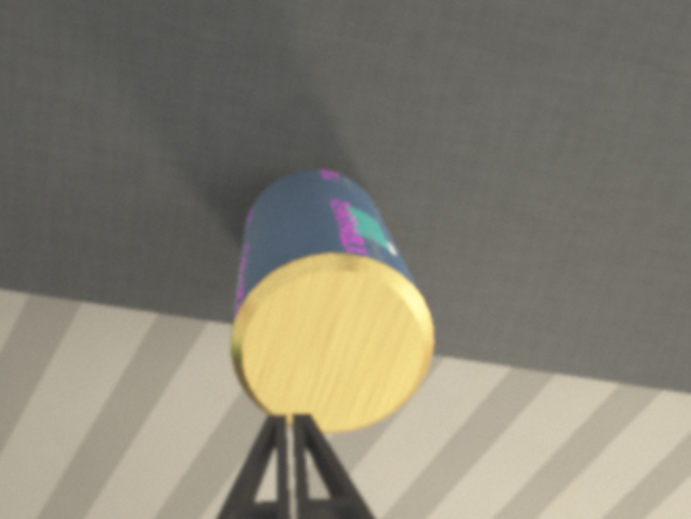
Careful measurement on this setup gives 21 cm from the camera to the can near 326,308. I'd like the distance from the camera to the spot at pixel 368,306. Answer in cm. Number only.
21
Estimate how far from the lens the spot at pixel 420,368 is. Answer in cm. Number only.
22
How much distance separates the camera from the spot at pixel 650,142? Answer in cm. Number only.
34
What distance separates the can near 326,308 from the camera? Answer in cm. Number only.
21
